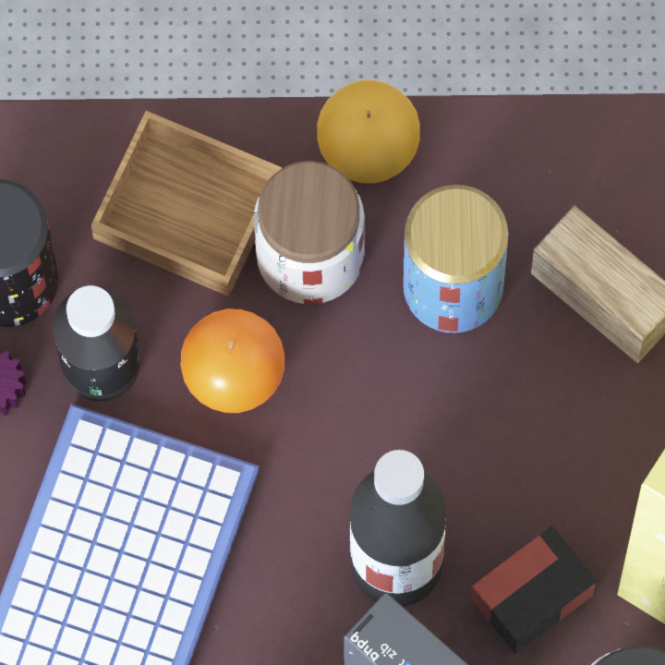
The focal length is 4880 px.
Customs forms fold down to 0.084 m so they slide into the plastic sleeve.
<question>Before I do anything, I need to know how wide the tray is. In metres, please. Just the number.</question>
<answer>0.1</answer>
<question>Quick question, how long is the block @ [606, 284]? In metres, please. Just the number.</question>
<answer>0.1</answer>
